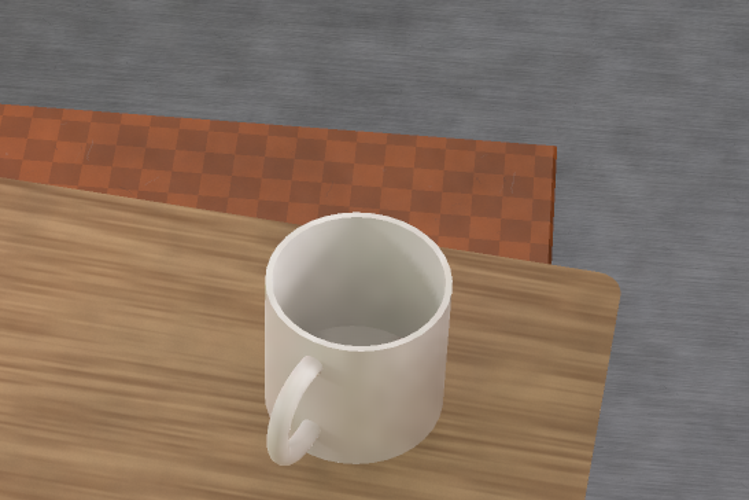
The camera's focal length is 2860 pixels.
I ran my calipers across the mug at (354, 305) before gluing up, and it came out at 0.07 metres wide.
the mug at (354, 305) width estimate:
0.07 metres.
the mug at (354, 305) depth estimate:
1.15 metres.
